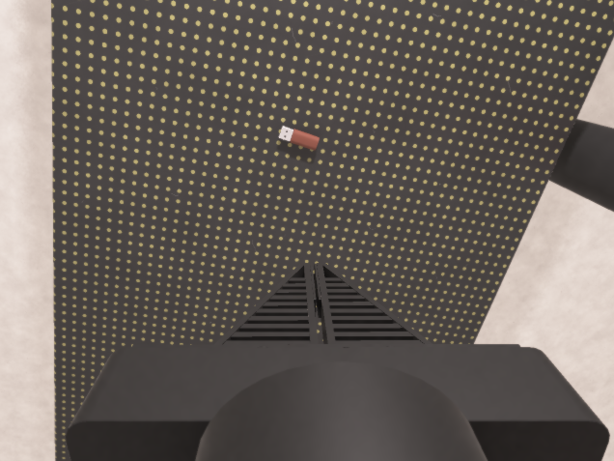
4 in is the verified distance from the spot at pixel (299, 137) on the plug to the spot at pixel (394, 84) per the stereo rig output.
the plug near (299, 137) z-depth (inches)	16
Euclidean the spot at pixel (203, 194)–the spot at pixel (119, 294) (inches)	6
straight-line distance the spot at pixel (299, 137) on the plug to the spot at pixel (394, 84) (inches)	4
